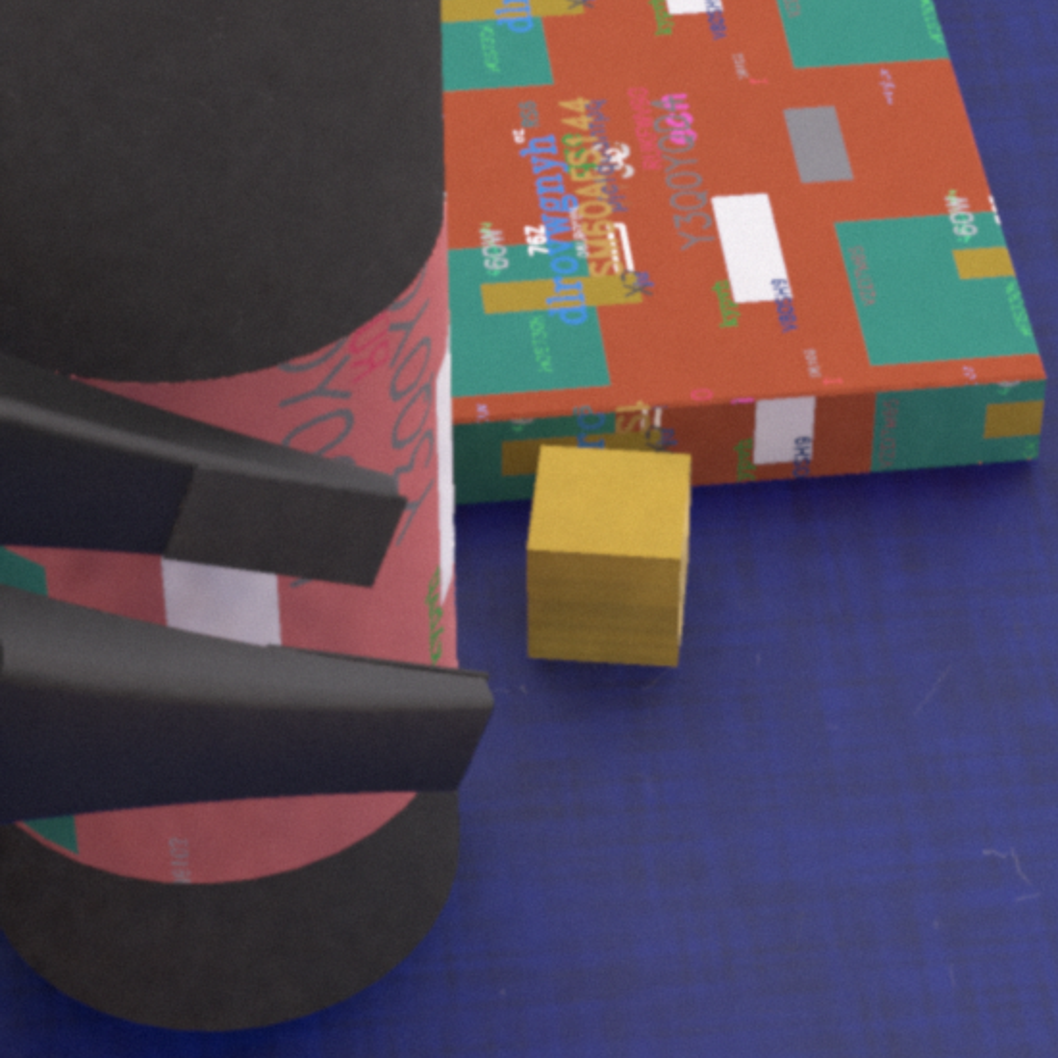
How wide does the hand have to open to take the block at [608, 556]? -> 30mm
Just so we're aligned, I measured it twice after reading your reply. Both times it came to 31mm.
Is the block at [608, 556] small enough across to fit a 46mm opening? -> yes
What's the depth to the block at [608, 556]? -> 816mm
